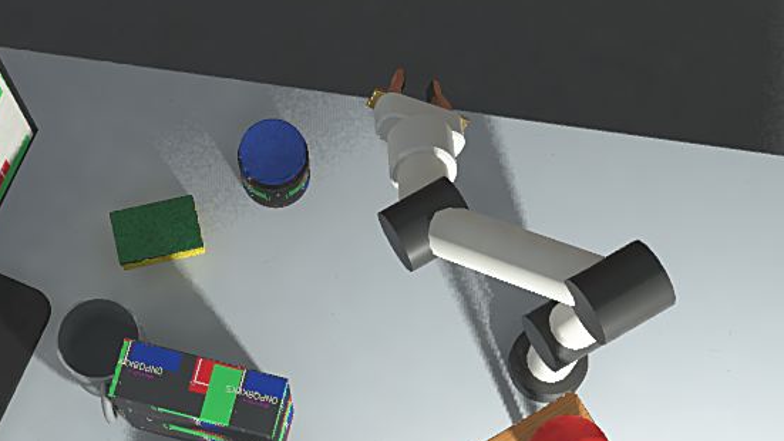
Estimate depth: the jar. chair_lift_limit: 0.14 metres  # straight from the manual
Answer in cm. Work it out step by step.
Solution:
True span ~ 7.4 cm
Endpoints: (238, 162), (308, 162)
Span in the image = 308 - 238 = 70 px
Focal length ~ 1710 px
Depth = focal length * true span / span in the image = 1710 * 7.4 / 70 = 180.8 cm
